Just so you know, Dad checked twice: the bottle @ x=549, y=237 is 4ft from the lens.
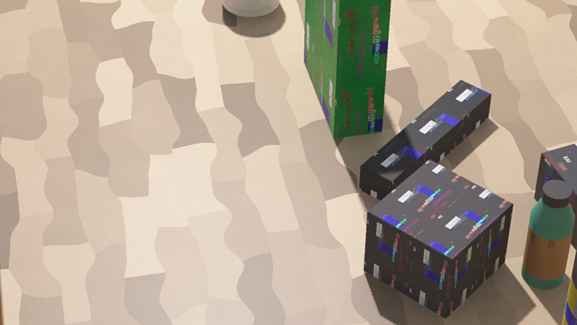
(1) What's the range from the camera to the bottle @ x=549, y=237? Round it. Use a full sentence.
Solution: Relative to the camera, the bottle @ x=549, y=237 sits at a depth of 4ft.
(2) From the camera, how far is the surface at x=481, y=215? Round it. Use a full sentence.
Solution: The range from the camera to the surface at x=481, y=215 is 4ft.
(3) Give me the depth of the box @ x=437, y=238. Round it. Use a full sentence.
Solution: The distance from the camera to the box @ x=437, y=238 is 4ft.
